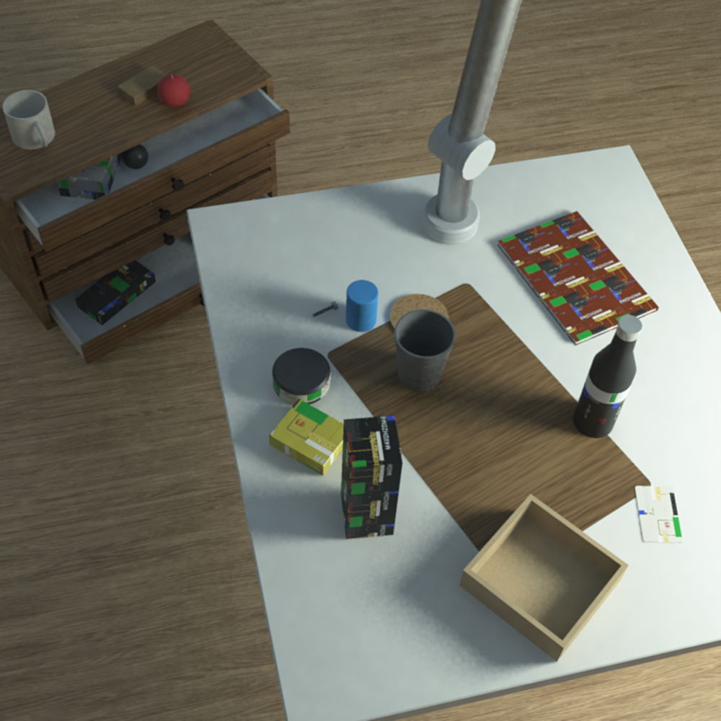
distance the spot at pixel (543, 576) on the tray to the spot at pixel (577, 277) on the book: 0.52 metres
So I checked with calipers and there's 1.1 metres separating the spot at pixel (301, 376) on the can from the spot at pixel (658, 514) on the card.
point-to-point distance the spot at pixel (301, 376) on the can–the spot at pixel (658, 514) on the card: 1.1 metres
